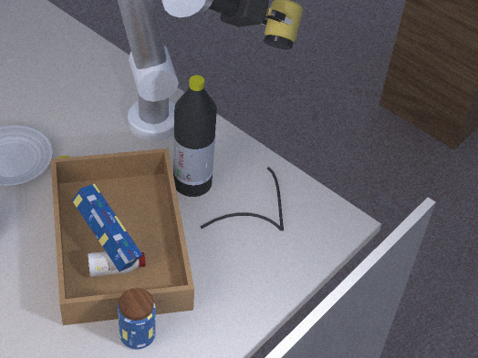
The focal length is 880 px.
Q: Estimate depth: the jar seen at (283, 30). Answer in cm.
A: 195 cm.
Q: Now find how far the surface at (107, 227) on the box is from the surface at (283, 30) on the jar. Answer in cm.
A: 59 cm.
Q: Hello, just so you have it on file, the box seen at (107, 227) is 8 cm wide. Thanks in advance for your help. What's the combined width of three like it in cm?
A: 24 cm.
